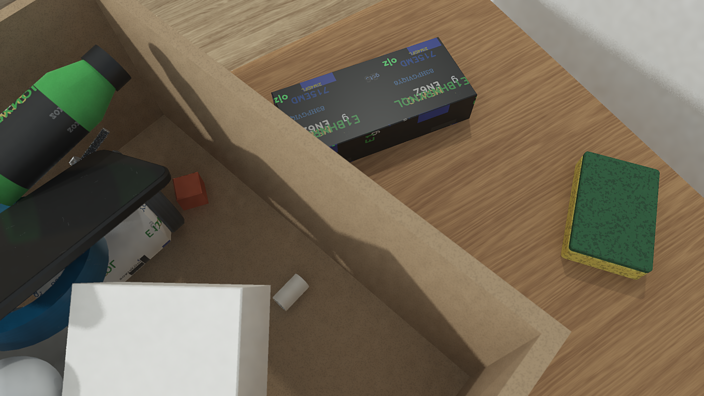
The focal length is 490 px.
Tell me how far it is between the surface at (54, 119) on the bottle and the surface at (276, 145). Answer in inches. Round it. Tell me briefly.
It comes to 5 inches.
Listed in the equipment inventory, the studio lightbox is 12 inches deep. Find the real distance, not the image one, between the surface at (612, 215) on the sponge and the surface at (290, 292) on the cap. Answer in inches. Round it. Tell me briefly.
That's roughly 11 inches.
